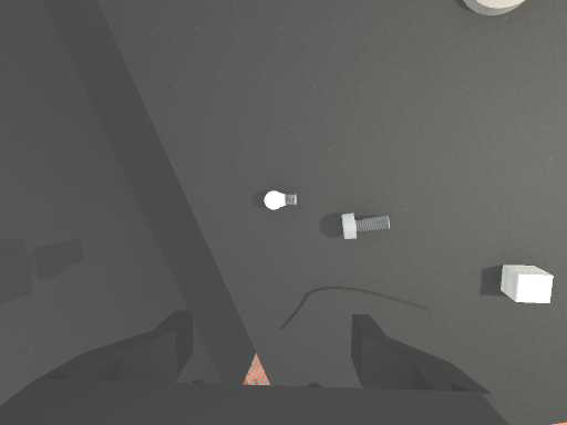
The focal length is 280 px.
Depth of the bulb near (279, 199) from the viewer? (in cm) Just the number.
42.1
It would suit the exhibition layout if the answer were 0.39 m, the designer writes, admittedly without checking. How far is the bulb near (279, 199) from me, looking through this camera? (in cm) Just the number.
42.1
